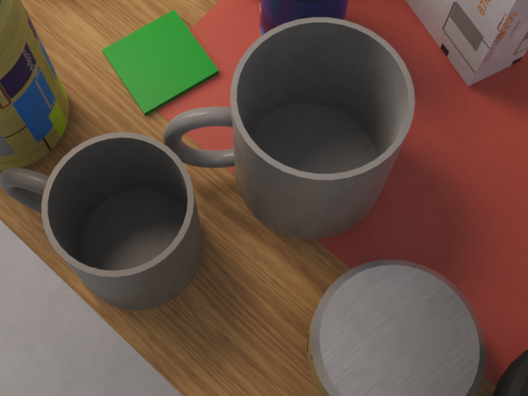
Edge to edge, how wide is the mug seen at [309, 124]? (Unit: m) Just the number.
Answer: 0.093
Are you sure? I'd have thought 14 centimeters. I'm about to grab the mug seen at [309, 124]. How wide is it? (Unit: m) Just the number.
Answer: 0.093
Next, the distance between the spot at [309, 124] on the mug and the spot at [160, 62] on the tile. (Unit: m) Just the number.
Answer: 0.101
